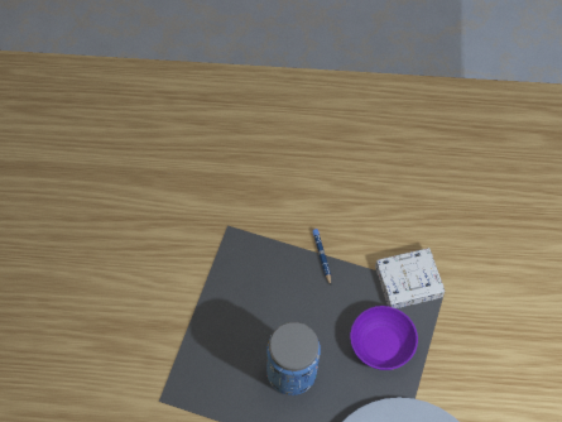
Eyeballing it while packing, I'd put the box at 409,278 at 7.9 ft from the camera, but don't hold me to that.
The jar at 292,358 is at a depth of 4.6 ft.
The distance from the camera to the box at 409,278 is 5.2 ft.
